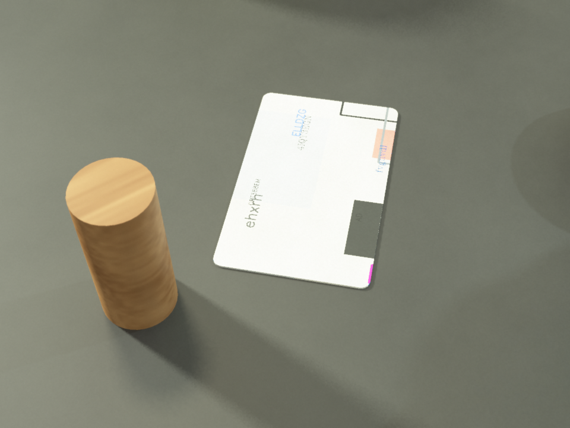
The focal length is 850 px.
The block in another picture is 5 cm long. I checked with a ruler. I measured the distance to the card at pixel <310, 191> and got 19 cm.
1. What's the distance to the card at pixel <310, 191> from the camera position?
19 cm
